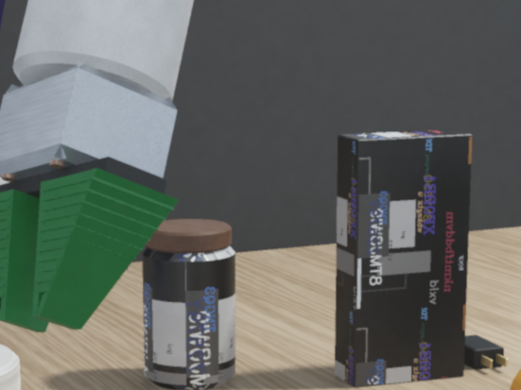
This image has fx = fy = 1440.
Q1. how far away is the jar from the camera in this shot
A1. ~40.5 inches

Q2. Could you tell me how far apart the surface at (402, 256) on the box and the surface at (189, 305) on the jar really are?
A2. ~6.2 inches

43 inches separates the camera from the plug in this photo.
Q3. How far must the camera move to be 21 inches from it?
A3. 22 inches

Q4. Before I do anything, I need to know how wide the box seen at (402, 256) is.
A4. ~3.8 inches

